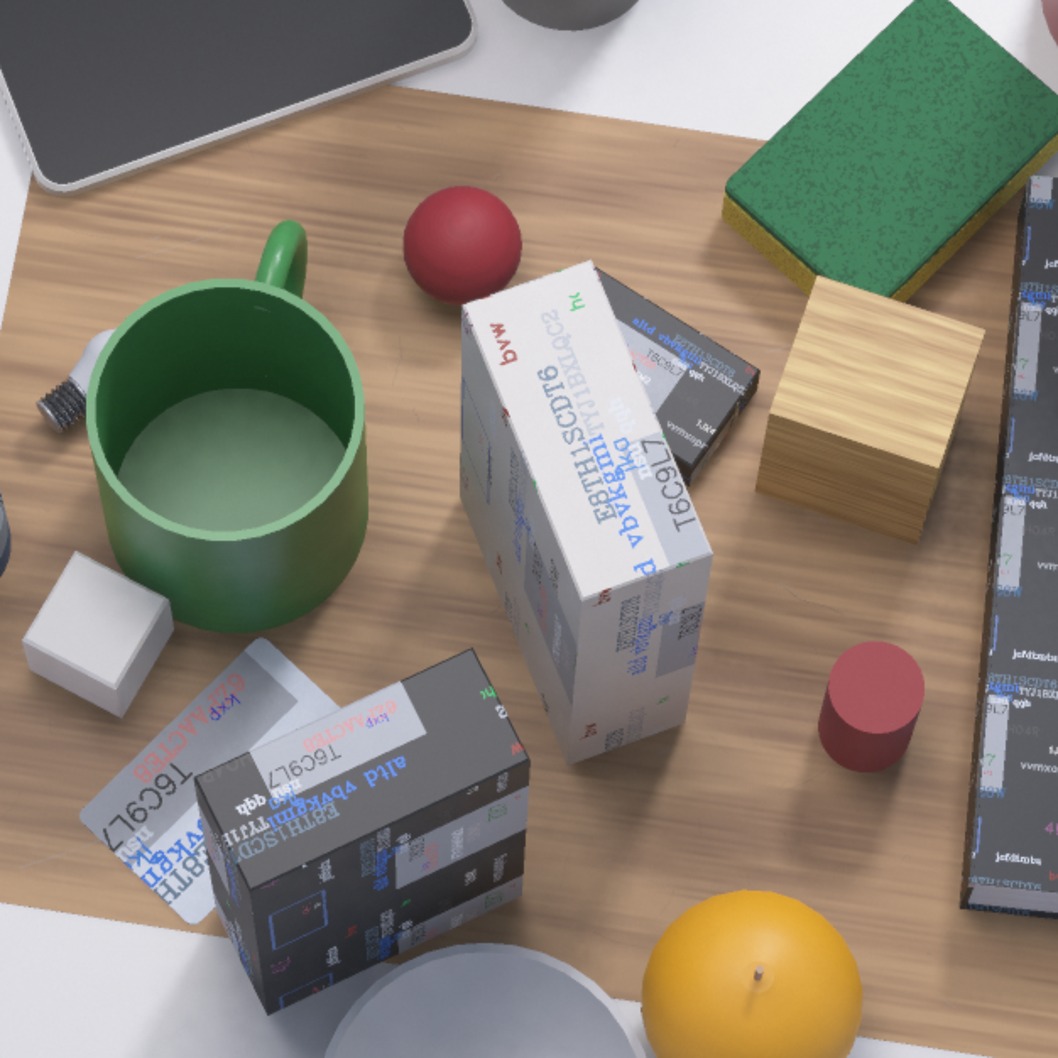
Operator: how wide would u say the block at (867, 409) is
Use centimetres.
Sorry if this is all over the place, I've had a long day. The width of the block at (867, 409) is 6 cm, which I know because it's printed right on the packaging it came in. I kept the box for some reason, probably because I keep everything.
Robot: 6
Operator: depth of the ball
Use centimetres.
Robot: 175
